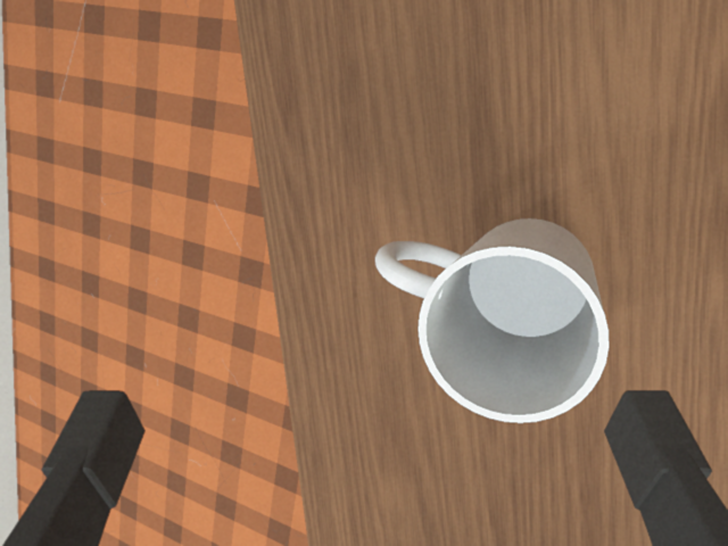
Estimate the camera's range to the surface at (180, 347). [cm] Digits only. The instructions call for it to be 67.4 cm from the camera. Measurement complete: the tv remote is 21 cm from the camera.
39.8

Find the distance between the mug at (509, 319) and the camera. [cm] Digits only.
29.2

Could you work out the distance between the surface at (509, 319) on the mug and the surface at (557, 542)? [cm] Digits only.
14.7

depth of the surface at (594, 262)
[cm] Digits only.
27.3

